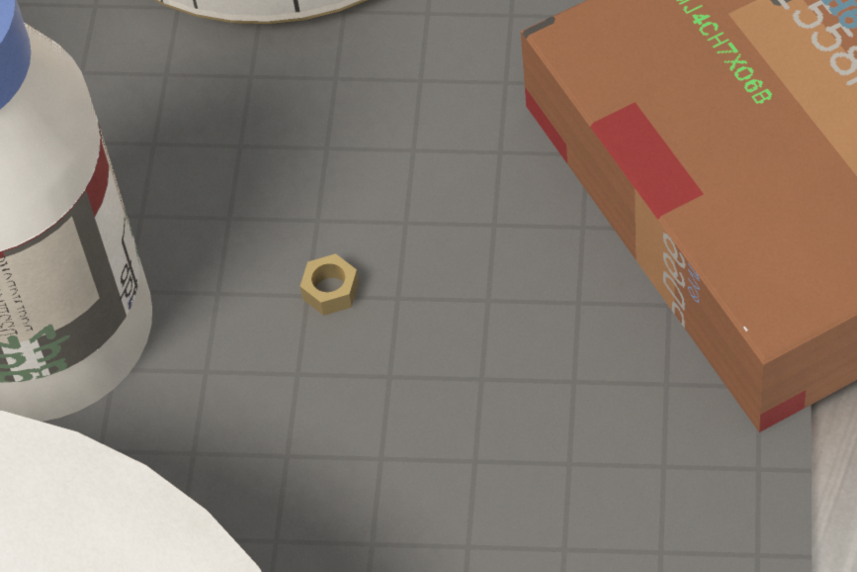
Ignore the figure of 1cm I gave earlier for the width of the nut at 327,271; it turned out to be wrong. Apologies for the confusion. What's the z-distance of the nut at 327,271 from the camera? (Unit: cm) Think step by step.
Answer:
Actual span ≈ 1.1 cm
Endpoints: (302, 292), (357, 276)
Span in pixels = √((357 - 302)² + (292 - 276)²) = 57 px
Focal length ≈ 2570 px
Depth = focal length × actual span / span in pixels = 2570 × 1.1 / 57 = 49.6 cm
